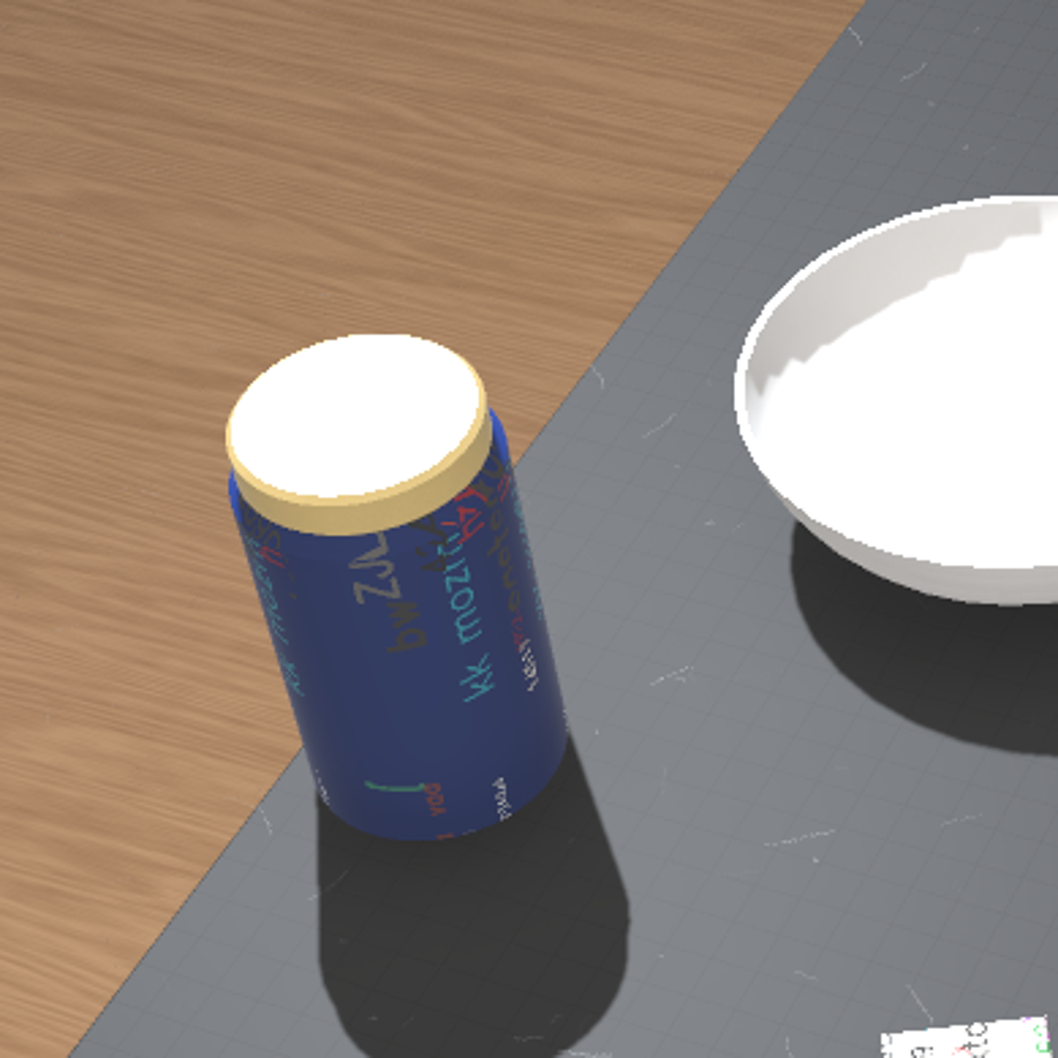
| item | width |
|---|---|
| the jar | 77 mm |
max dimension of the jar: 154 mm
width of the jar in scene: 77 mm
